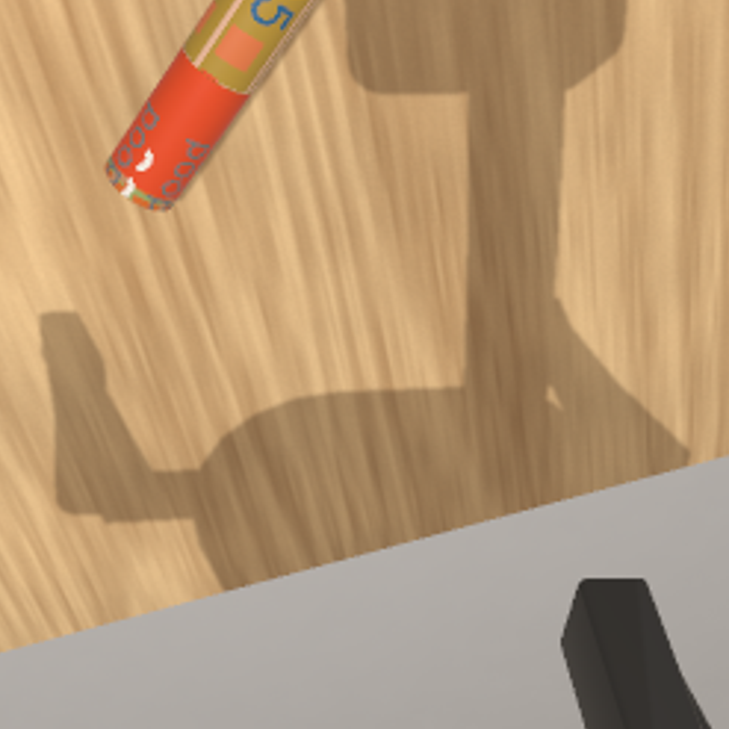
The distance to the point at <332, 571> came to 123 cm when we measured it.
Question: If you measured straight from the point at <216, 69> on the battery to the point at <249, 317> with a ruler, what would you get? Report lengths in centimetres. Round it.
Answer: Straight line: 6 cm.

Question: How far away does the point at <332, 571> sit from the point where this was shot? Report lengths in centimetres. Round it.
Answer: The depth is 123 cm.

